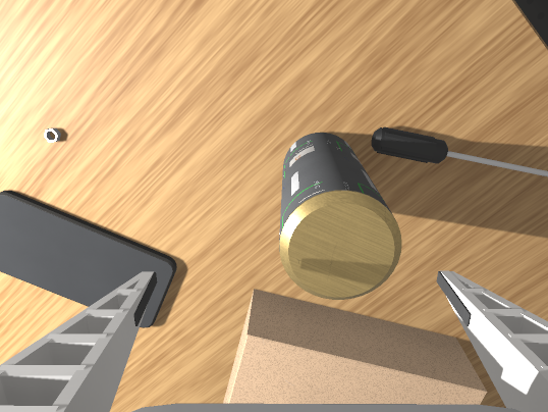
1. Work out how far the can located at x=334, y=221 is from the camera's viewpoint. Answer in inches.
6.7 inches.
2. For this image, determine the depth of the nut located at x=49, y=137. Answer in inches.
The camera is 11.7 inches from the nut located at x=49, y=137.
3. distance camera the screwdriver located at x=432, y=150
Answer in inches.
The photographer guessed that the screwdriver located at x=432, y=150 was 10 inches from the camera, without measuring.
The camera is 10.9 inches from the screwdriver located at x=432, y=150.
